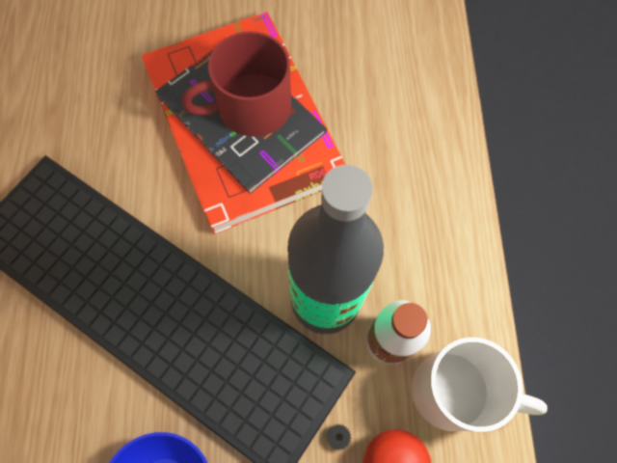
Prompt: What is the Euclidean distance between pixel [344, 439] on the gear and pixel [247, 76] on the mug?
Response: 42 centimetres

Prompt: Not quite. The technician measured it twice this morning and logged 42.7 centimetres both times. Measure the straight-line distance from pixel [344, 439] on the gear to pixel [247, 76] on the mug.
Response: 42.7 centimetres

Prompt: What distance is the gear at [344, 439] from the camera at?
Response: 56.7 centimetres

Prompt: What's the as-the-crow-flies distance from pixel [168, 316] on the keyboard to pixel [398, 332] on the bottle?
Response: 25.5 centimetres

